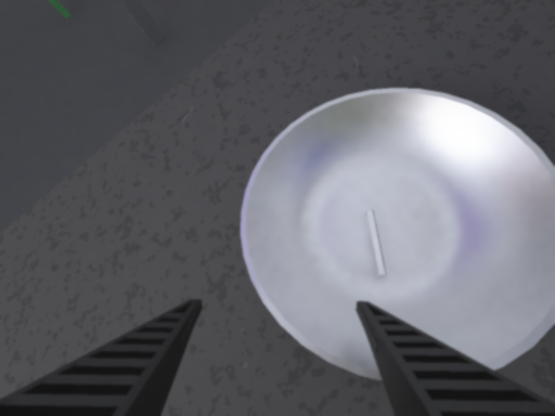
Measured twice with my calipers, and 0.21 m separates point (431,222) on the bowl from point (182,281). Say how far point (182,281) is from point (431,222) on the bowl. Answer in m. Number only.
0.21

